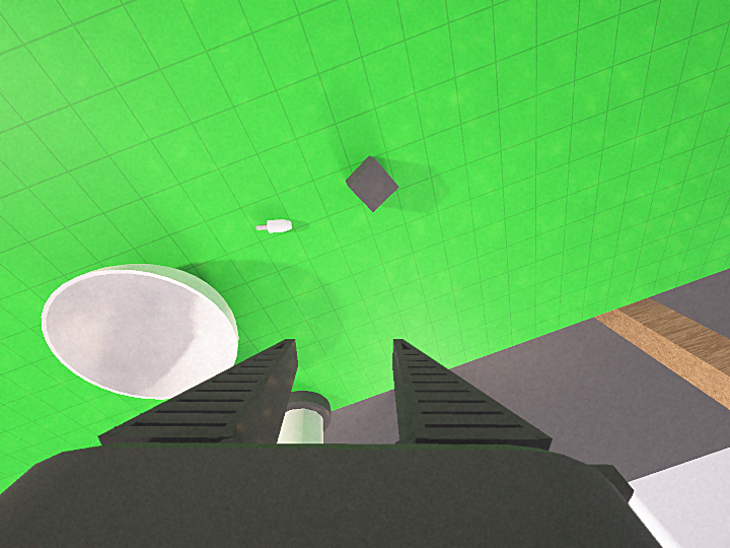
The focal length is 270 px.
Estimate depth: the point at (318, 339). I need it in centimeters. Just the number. 33.4
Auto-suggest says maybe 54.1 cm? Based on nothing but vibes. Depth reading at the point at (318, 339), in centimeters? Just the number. 33.4
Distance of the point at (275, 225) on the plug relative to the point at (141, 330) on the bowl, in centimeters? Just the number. 18.7
